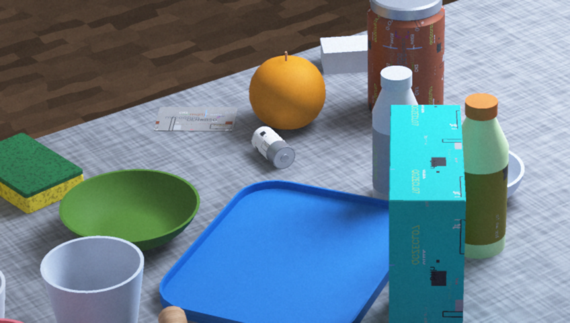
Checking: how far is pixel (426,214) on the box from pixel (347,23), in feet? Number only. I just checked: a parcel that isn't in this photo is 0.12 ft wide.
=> 8.7
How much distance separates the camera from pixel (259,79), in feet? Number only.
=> 6.1
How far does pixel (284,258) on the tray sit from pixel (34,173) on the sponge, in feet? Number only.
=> 0.9
